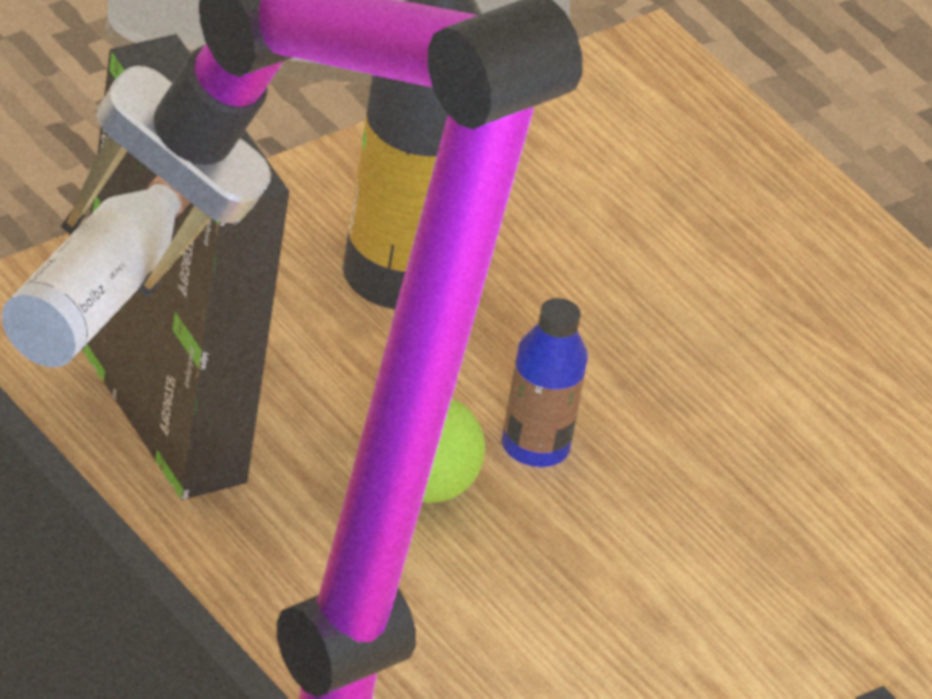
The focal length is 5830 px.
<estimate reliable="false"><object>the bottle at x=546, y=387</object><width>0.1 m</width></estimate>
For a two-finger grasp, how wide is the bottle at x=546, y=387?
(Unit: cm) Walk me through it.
Distance: about 430.1 cm
Edge pixels: (512, 375), (581, 388)
Apparent size = sqrt((581 - 512)^2 + (388 - 375)^2) = 70 px
True size = distance * apparent size / focal length = 430.1 * 70 / 5830 = 5.2 cm
